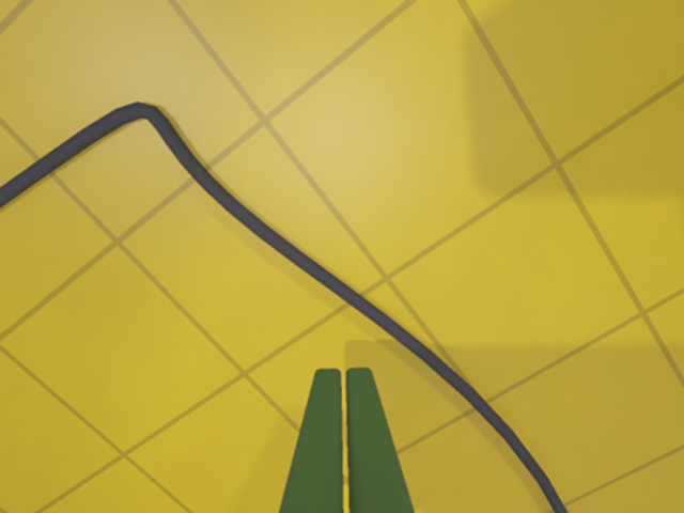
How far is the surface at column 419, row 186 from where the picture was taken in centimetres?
11.1
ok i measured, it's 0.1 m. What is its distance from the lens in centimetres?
10
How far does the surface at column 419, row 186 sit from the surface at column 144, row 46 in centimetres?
6.5
